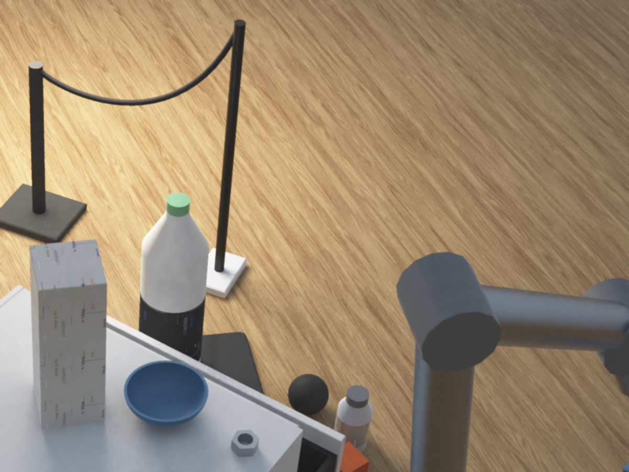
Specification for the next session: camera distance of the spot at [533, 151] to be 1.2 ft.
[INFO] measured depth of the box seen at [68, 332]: 4.5 ft
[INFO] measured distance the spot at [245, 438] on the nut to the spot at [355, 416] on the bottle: 1.3 ft
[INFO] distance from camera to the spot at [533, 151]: 8.1 ft
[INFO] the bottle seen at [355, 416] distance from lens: 6 ft
